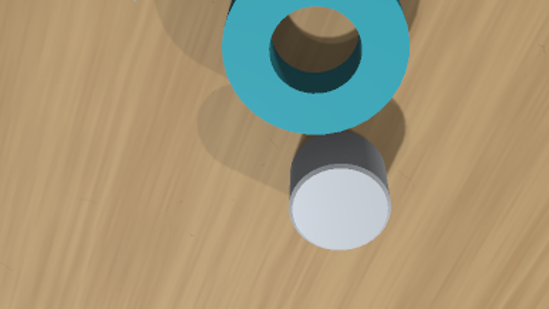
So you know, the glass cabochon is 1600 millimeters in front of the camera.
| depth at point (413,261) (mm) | 346 |
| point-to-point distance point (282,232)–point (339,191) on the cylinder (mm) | 51 |
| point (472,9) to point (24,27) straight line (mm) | 163 |
